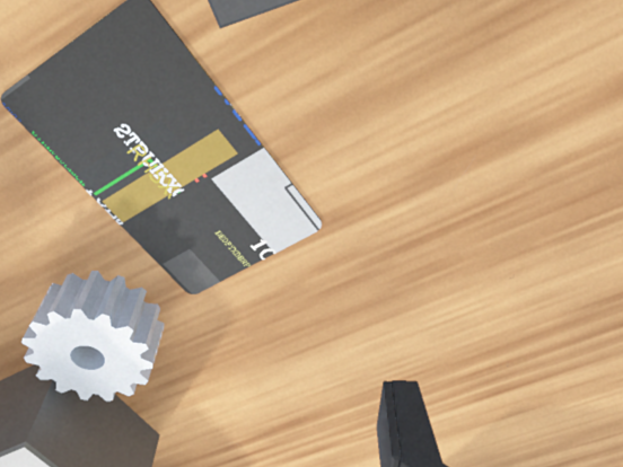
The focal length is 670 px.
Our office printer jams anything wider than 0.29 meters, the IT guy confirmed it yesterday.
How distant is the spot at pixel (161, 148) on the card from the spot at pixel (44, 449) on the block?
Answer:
0.11 meters
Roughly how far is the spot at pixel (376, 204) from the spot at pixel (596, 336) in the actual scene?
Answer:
0.1 meters
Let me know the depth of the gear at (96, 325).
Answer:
0.21 meters
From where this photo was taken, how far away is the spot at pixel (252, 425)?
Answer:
0.27 meters
